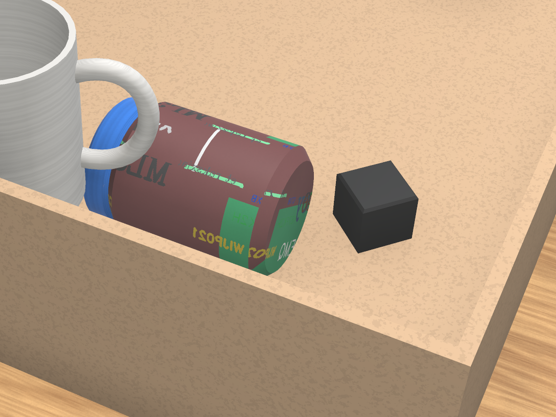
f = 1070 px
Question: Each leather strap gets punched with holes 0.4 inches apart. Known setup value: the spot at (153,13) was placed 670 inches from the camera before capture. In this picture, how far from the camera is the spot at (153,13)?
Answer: 670 inches can't be right. It looks like about 28.5 inches.

